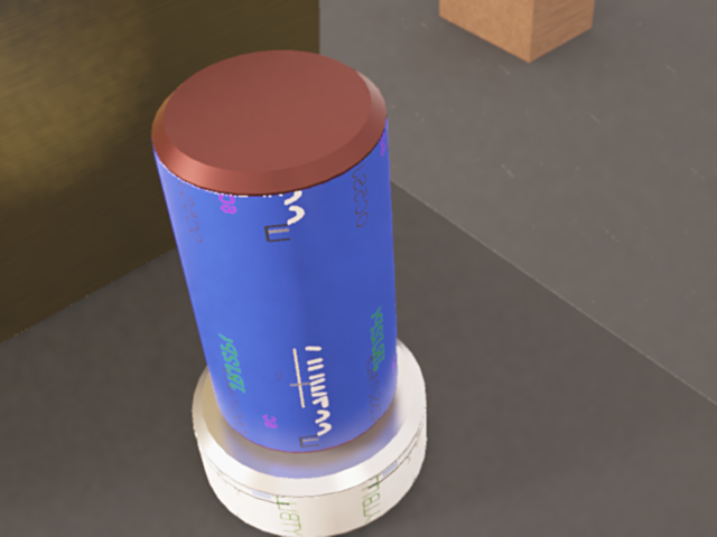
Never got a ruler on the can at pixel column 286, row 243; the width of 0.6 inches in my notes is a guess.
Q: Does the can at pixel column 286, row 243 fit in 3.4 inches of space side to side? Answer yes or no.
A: Yes
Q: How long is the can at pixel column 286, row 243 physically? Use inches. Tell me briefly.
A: The longest visible dimension of the can at pixel column 286, row 243 is 5.2 inches.
